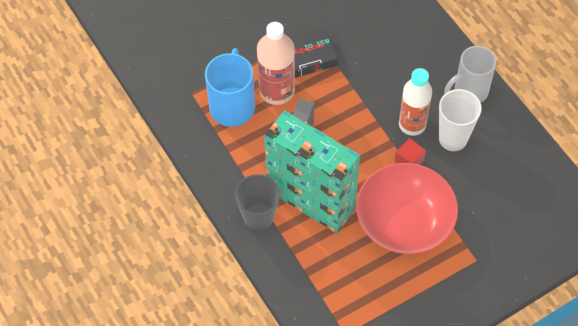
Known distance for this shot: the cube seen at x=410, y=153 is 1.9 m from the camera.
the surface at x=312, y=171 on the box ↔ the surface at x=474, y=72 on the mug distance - 0.41 m
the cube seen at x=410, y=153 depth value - 1.9 m
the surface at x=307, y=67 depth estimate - 1.99 m
